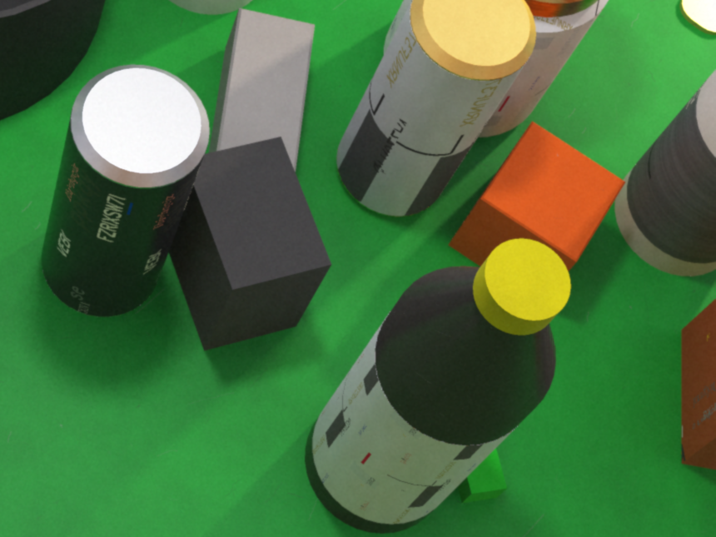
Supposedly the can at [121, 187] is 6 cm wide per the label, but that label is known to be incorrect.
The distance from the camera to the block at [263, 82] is 79.2 cm.
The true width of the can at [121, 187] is 5.1 cm.
